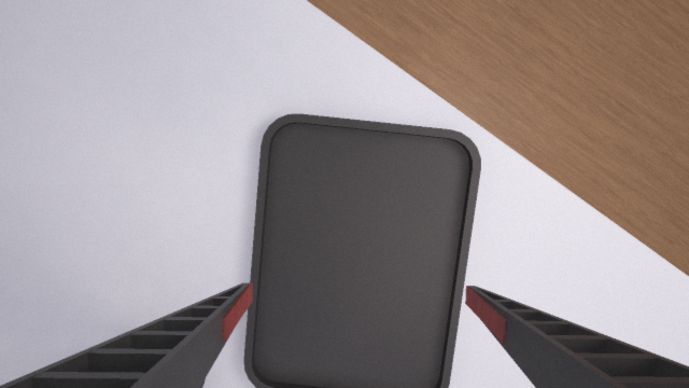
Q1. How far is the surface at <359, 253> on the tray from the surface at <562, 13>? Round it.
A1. about 1.35 meters

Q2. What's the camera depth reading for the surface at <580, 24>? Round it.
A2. about 1.18 meters

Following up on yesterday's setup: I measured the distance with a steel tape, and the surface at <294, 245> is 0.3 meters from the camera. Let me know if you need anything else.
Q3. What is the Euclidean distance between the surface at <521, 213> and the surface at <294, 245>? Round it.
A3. about 0.21 meters

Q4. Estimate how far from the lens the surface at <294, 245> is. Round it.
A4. 0.3 meters

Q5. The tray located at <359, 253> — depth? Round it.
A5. about 0.3 meters

